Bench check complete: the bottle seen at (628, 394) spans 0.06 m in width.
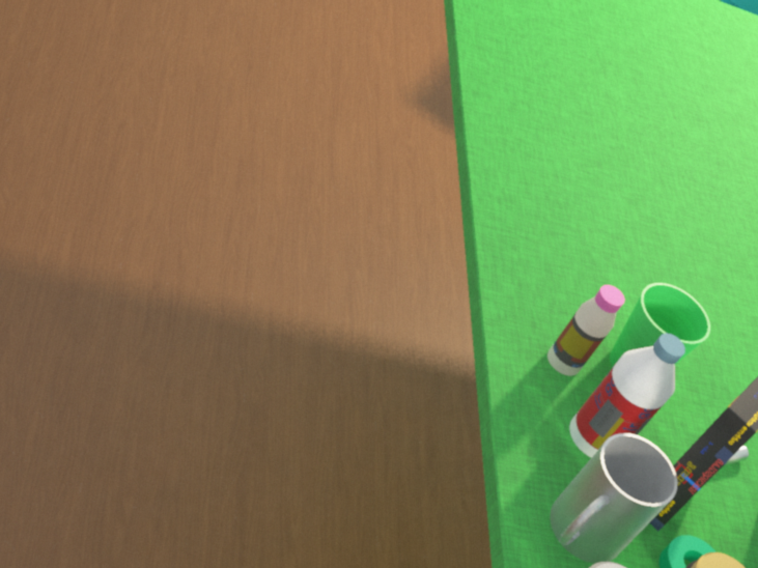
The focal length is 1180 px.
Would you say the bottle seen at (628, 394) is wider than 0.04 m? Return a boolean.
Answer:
true
